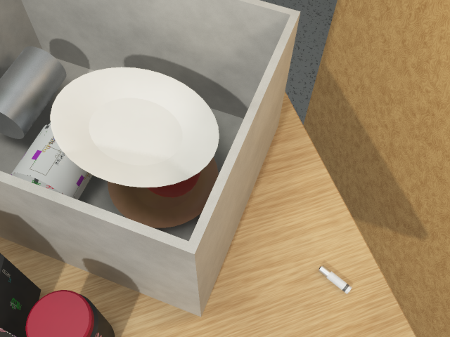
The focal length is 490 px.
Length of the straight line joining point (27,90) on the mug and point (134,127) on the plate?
roughly 175 mm
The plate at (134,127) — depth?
The camera is 565 mm from the plate at (134,127).
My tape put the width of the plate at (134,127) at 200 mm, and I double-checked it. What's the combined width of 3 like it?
That would be 600 mm.
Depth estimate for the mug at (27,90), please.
679 mm.
